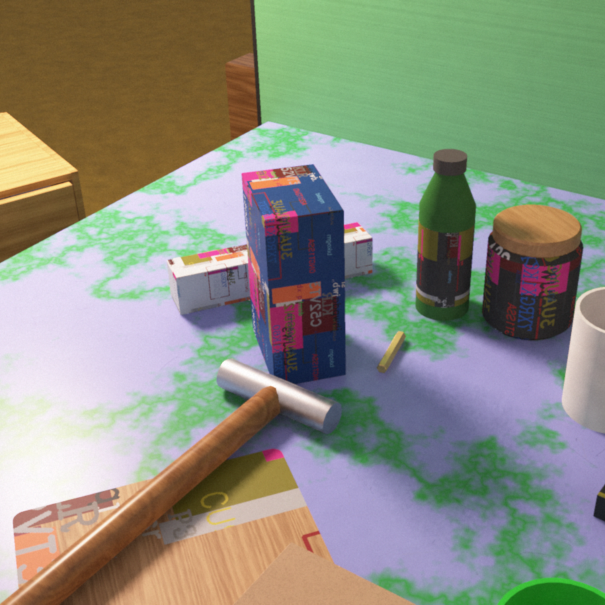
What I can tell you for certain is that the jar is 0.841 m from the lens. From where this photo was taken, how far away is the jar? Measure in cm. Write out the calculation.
Distance: about 84.1 cm, as given
There's nothing to calculate: the depth is 84.1 cm.
